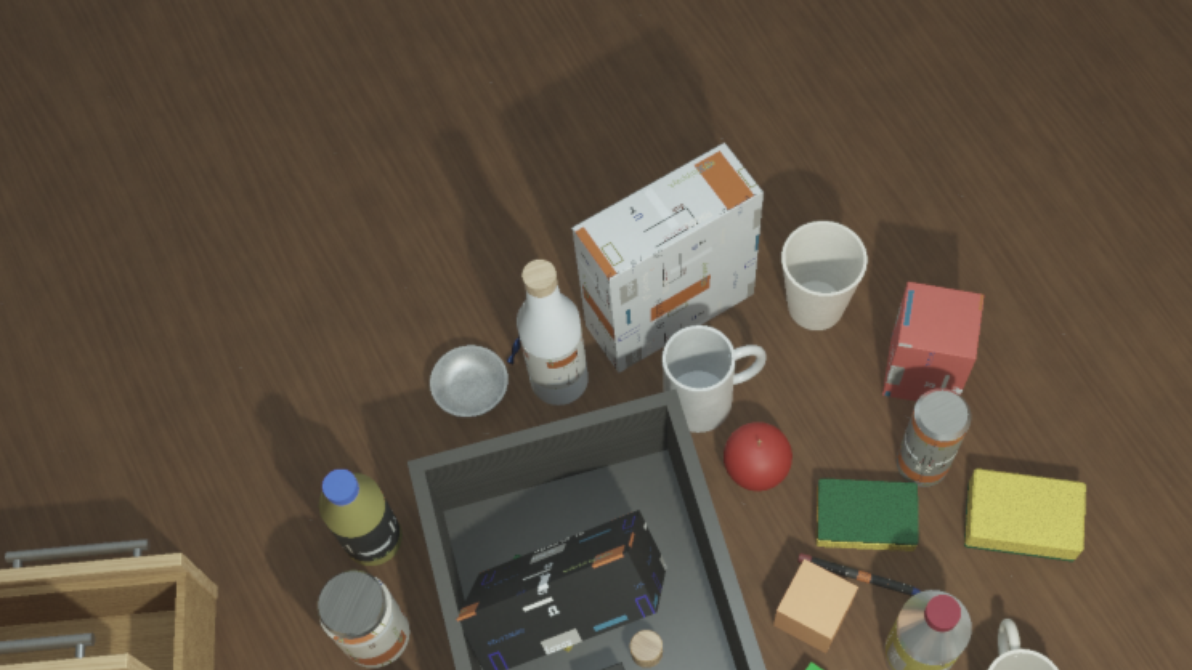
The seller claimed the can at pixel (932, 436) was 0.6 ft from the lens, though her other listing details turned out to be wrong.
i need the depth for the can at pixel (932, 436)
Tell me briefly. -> It's 4.5 ft away.
